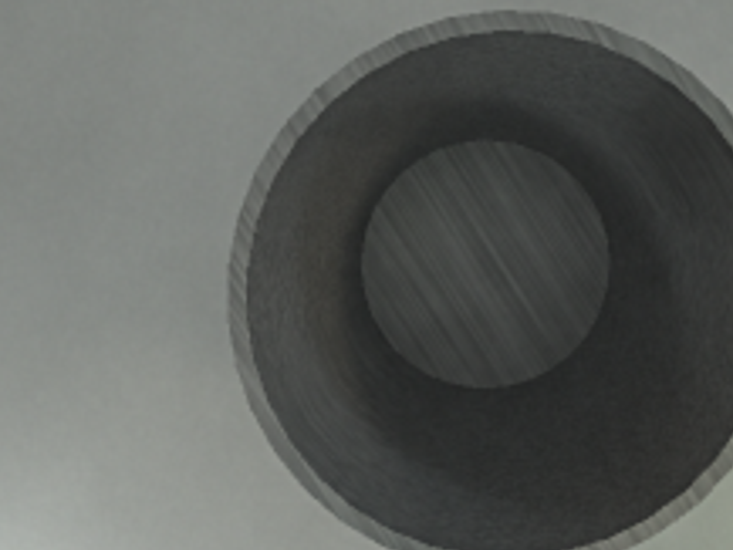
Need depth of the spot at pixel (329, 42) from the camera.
28.2 cm
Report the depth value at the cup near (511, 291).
28 cm
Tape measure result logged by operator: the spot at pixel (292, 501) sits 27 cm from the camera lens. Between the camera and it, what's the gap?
27 cm
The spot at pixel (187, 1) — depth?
26.3 cm
